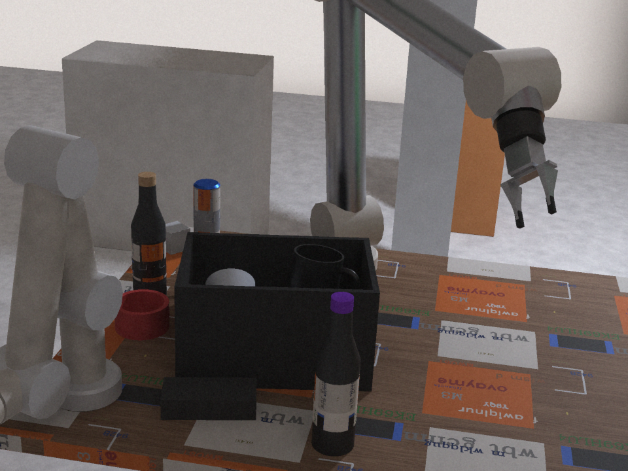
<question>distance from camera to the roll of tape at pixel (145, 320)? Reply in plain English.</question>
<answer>I'd estimate 154 cm.</answer>
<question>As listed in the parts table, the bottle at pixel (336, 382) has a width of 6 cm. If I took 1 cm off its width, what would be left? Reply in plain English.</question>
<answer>That would be 5 cm.</answer>
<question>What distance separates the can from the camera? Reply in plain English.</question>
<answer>Depth: 190 cm.</answer>
